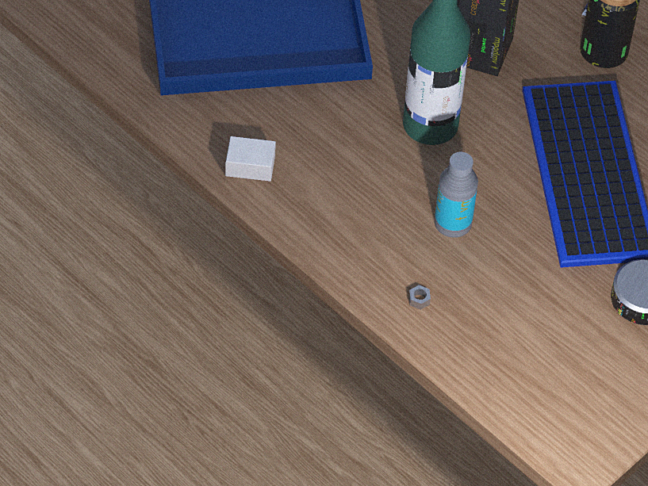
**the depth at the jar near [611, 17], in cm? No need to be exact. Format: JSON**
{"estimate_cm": 312}

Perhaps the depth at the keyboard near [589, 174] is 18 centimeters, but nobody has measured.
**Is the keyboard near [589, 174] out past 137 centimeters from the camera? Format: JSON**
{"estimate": true}

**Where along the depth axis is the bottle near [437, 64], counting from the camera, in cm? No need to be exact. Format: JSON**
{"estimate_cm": 298}

